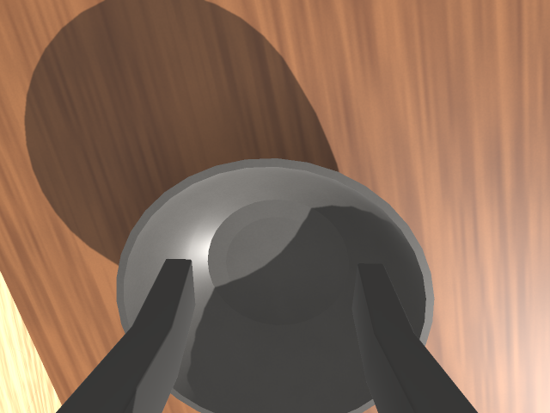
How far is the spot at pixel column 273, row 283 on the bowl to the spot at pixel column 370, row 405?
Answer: ~3 inches
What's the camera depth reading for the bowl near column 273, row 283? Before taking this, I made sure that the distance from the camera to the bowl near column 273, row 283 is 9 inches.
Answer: 9 inches
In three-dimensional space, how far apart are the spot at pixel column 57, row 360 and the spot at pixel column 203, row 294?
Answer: ~4 inches
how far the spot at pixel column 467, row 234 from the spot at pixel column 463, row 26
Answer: ~4 inches
